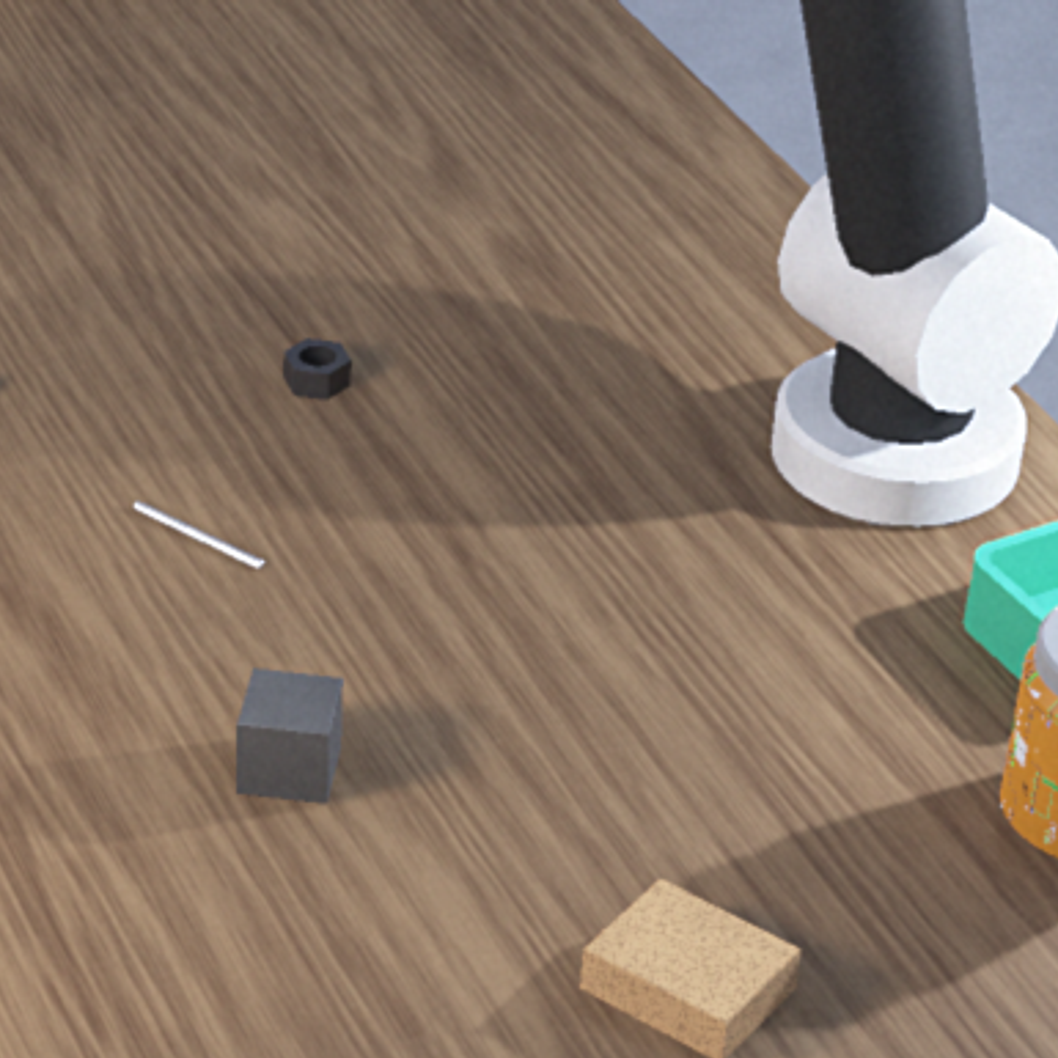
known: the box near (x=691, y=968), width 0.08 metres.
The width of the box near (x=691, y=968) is 0.08 metres.
